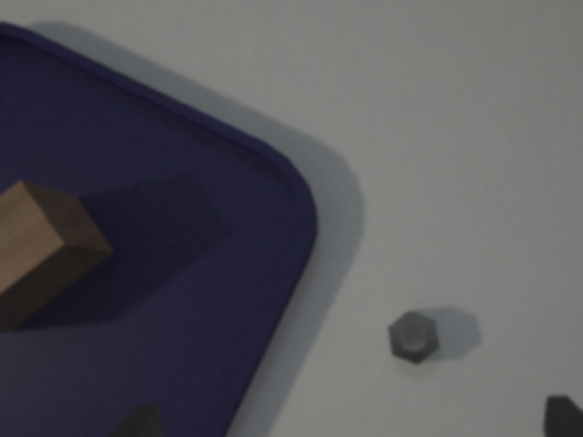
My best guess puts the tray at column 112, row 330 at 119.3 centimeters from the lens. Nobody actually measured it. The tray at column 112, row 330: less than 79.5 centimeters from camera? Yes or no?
yes

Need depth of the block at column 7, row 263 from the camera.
21.7 centimeters

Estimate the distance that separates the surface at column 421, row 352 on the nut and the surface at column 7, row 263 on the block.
16 centimeters

